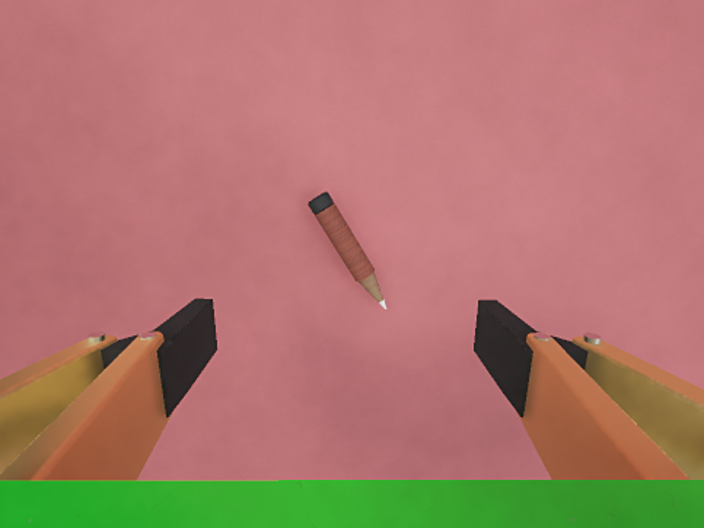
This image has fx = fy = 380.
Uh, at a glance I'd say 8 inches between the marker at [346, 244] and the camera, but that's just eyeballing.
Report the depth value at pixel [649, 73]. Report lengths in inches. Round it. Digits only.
9
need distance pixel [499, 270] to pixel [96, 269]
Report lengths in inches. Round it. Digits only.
10
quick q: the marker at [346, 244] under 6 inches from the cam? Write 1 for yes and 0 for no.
0
